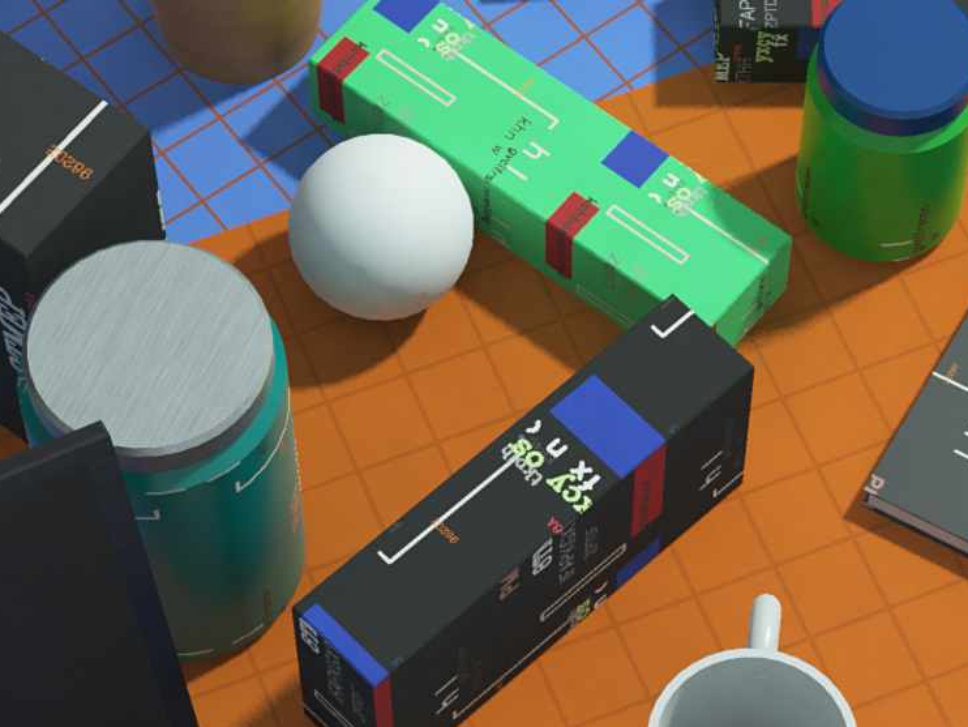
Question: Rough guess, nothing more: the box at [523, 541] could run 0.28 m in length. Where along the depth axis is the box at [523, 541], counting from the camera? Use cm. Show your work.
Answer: Actual size ≈ 19.2 cm
Edges: (312, 720), (740, 354)
Apparent size = √((740 − 312)² + (720 − 354)²) = 563 px
Focal length ≈ 3850 px
Distance = focal length × actual size / apparent size = 3850 × 19.2 / 563 = 131.3 cm
